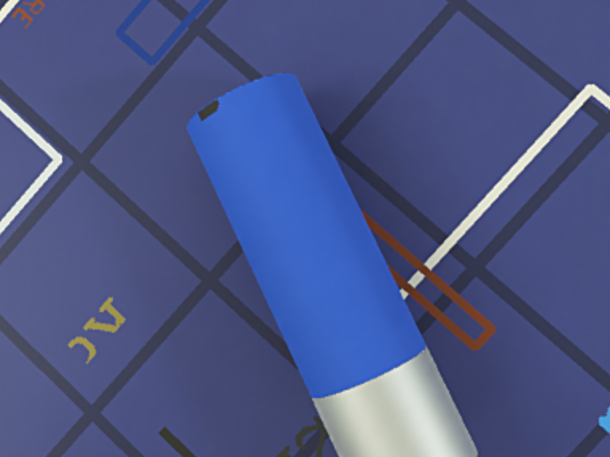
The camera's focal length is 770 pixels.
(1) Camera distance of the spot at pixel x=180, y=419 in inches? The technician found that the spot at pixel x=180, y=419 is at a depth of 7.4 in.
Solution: 7.4 in
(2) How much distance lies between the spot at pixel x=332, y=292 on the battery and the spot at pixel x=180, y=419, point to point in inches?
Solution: 2.3 in
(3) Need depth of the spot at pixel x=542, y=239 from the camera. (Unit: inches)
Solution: 7.2 in
